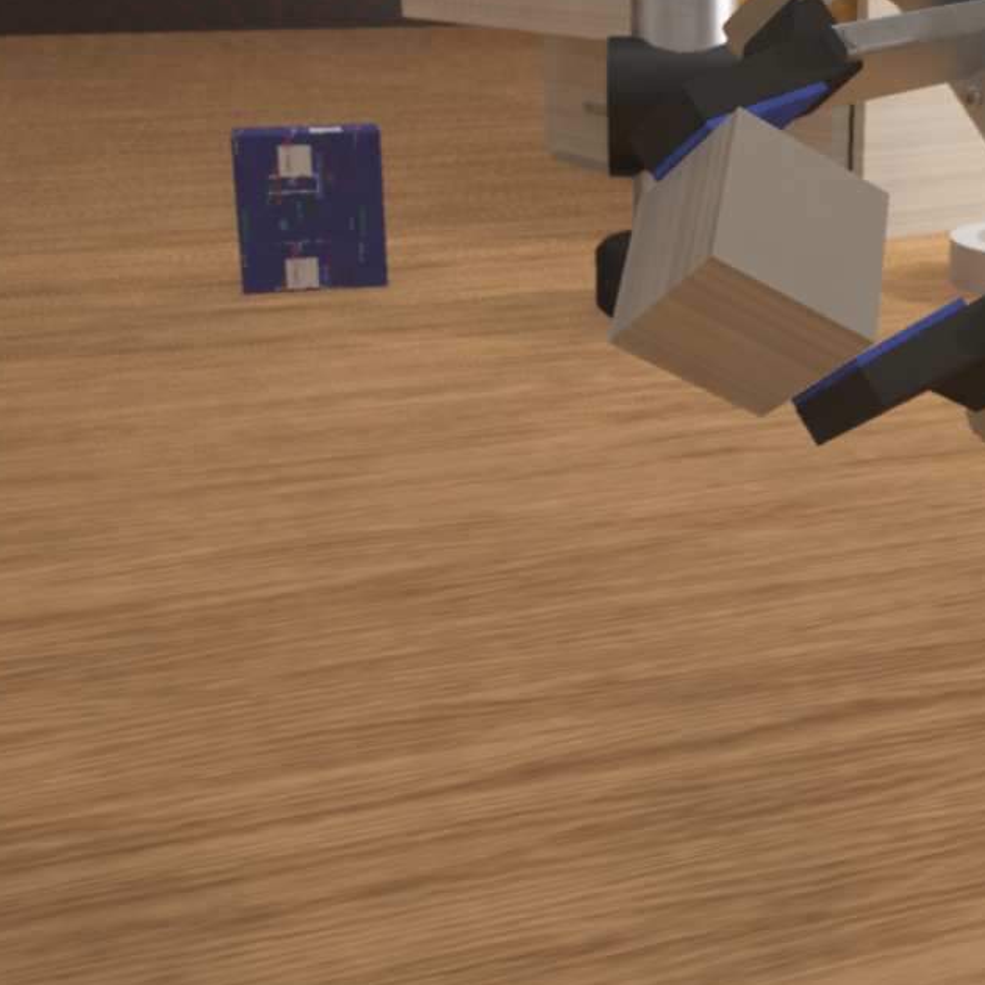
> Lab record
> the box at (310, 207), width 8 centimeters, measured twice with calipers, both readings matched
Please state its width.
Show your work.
Actual size ≈ 8.0 cm (your figure)
Answer: 8.0 cm
